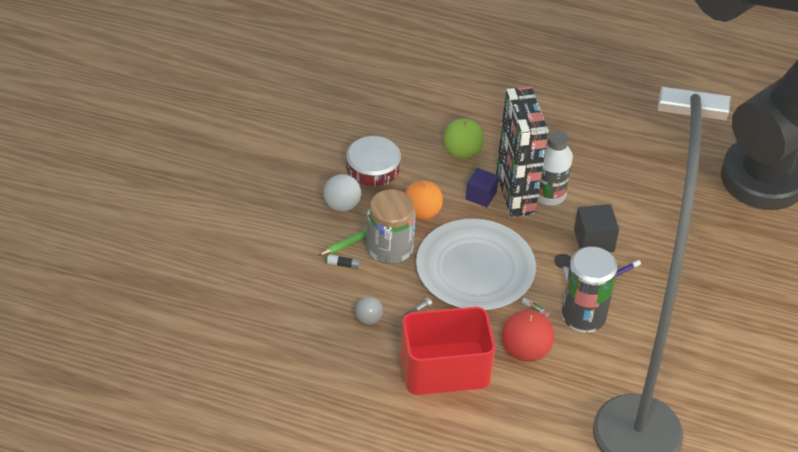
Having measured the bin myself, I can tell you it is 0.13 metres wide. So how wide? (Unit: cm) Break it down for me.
Actual span = 13.0 cm (your figure)
Answer: 13.0 cm
